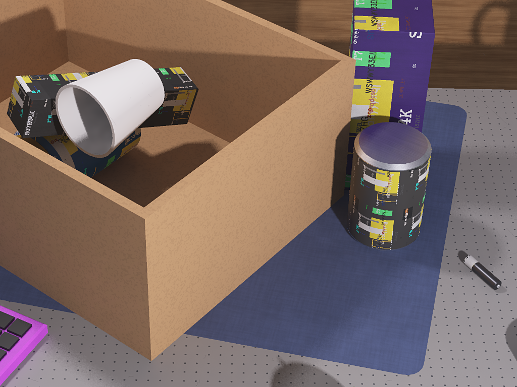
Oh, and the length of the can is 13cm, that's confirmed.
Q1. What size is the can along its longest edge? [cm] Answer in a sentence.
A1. Along its longest axis, the can measures 13cm.

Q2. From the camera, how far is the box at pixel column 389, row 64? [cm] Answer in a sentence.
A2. Measured from the camera, the box at pixel column 389, row 64 is 123.9cm away.

